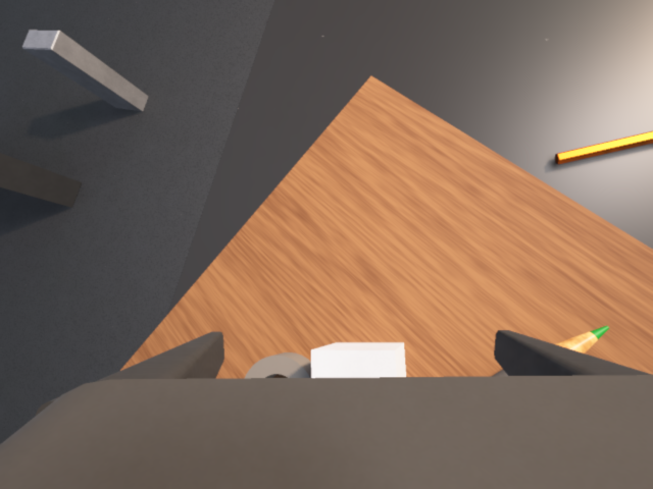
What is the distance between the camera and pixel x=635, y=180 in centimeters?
19.9 cm
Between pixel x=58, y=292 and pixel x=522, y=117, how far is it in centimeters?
198.9 cm
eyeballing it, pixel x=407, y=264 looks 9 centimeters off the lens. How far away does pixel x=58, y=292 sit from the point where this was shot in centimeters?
159.4 cm
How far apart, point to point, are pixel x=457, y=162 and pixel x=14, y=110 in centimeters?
274.6 cm
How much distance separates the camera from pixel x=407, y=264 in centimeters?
23 cm
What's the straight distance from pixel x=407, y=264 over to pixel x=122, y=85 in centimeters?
178.9 cm
